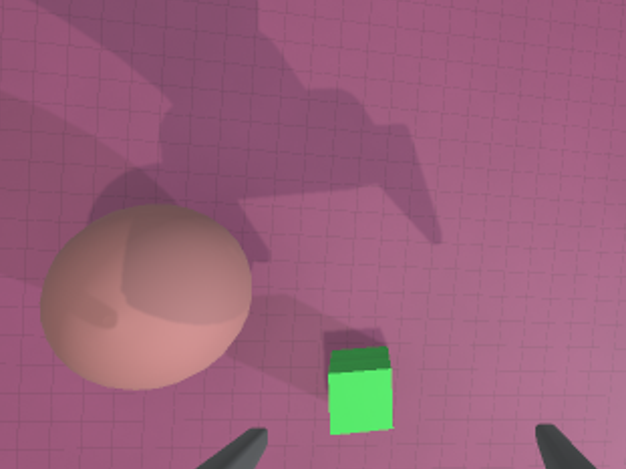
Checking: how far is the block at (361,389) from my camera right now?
The depth is 201 mm.

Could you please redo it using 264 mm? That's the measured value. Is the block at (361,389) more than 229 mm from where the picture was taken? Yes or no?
Yes

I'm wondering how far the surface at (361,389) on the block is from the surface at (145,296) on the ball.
121 mm

